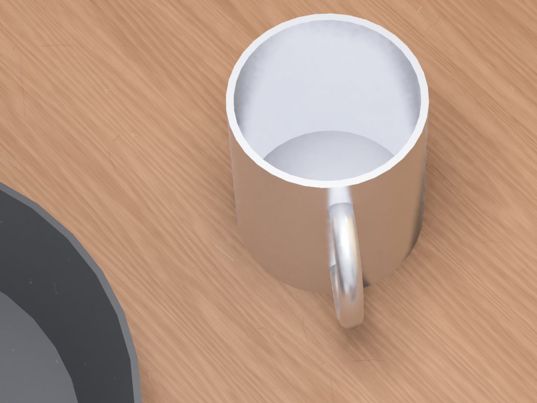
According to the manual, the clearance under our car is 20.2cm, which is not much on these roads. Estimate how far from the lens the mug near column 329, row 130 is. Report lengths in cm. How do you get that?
Real span ≈ 7.8 cm
Endpoints: (232, 166), (425, 175)
Apparent span = √((425 - 232)² + (175 - 166)²) = 193 px
Focal length ≈ 2360 px
Distance = focal length · real span / apparent span = 2360 · 7.8 / 193 = 95.4 cm
